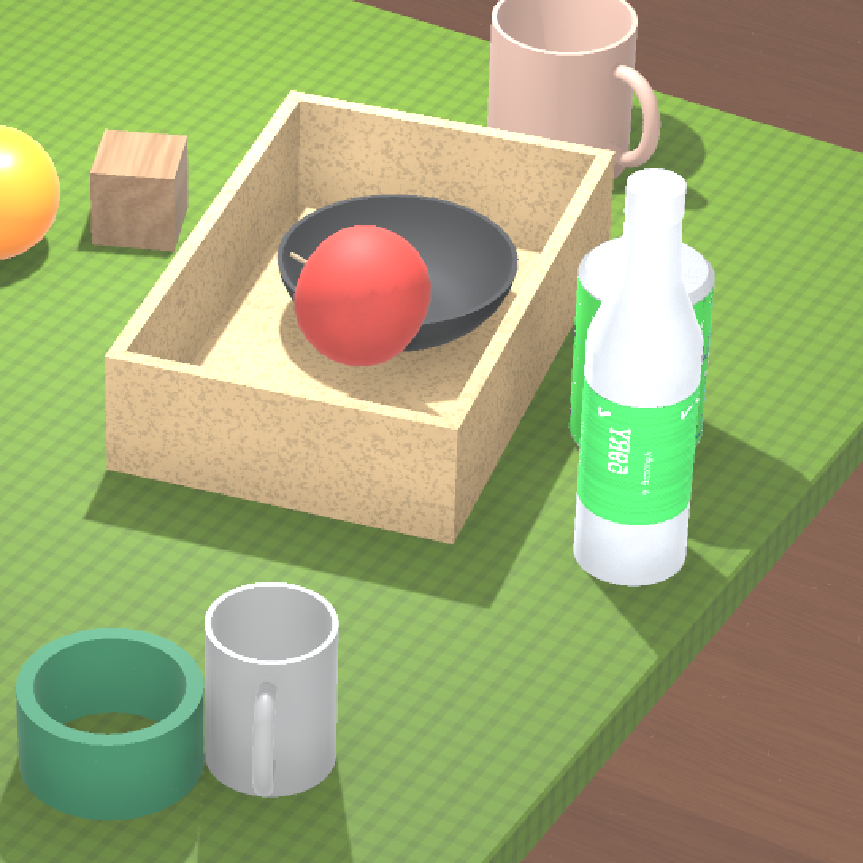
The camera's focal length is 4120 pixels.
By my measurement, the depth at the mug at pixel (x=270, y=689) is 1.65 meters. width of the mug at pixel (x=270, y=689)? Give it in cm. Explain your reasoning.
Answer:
Depth = 165.0 cm (from the question)
Edge pixels: (205, 690), (337, 690)
Apparent size = 337 - 205 = 132 px
Physical size = depth · apparent size / focal length = 165.0 · 132 / 4120 = 5.3 cm
